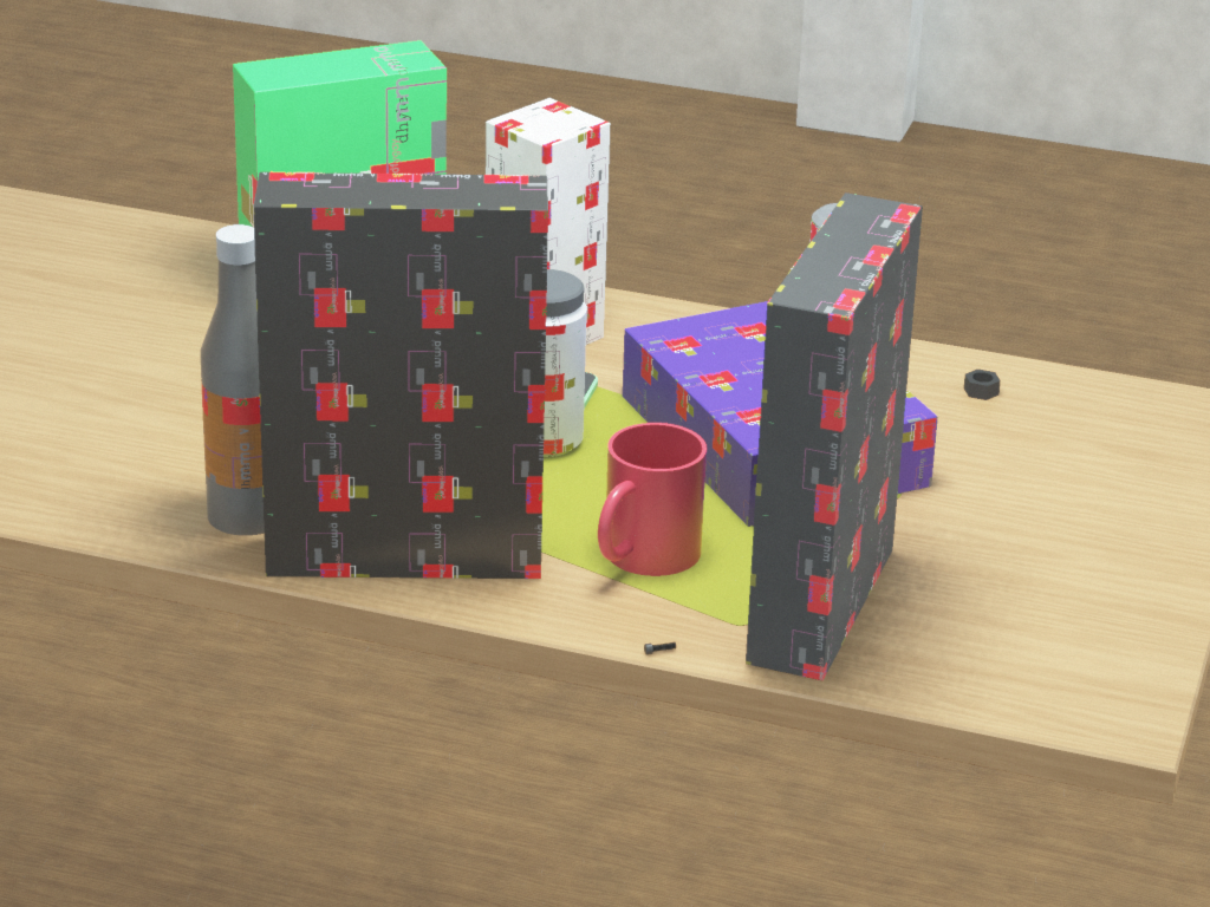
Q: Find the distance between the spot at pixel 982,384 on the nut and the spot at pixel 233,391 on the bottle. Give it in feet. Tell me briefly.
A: Looks like 2.1ft.
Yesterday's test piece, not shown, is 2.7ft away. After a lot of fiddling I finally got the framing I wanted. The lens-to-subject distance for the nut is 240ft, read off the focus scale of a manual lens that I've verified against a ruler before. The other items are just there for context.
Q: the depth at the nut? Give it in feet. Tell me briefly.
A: I think there's been a mix-up: it looks like 7.9ft, not 240ft.
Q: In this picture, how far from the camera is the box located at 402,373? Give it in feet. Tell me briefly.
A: About 6.8ft.
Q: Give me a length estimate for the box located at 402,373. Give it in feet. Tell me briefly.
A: That's around 1ft.
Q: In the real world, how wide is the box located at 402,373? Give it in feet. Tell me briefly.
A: Just about 0.6ft.
